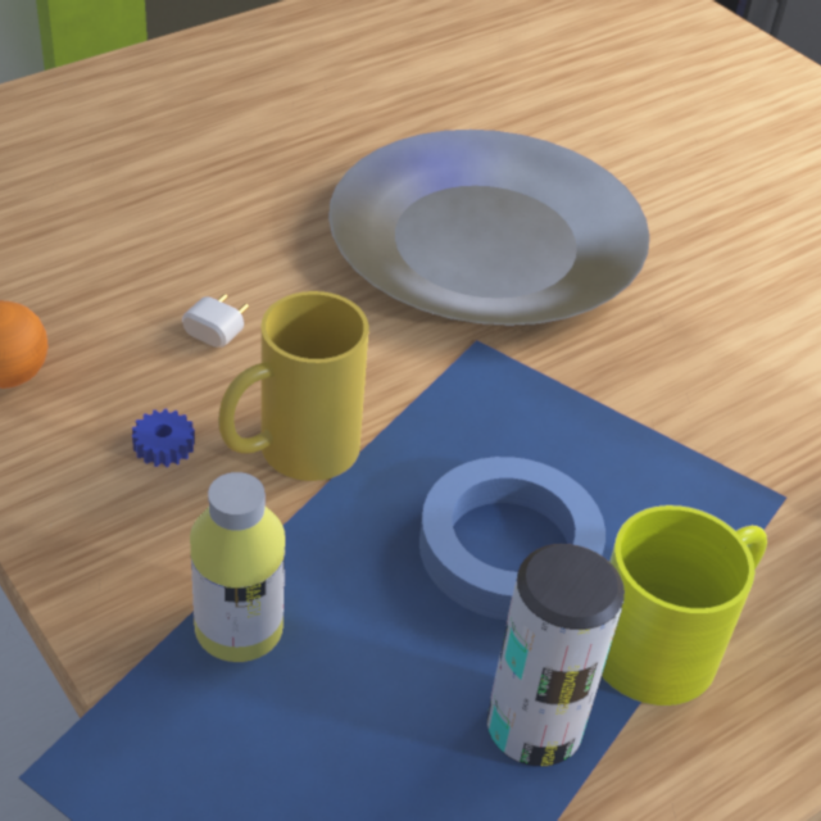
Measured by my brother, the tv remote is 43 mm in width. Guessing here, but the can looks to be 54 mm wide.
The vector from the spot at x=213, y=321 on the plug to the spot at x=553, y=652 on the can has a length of 399 mm.
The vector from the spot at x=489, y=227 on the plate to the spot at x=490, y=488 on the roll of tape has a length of 291 mm.
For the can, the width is 51 mm.
